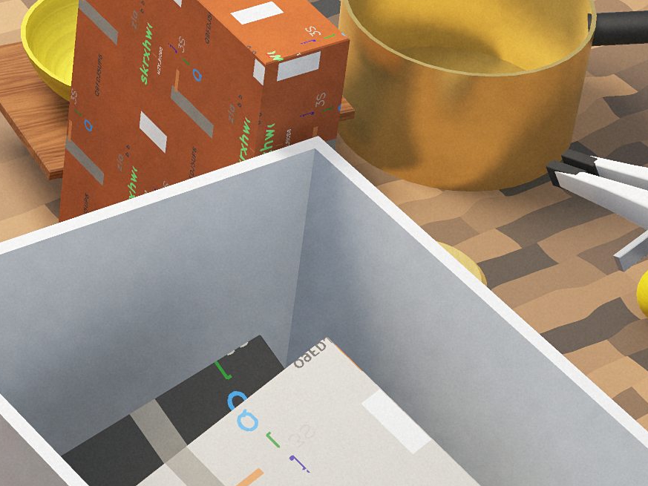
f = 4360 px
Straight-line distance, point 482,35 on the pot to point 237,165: 0.5 m.
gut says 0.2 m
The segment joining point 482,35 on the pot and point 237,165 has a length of 0.5 m.
